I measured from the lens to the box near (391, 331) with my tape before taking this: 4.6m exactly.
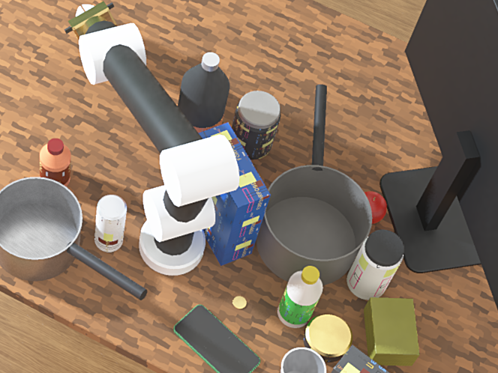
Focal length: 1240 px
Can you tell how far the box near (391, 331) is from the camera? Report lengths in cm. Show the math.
Distance: about 460.0 cm (from the question)
There's nothing to calculate: the depth is 460.0 cm.
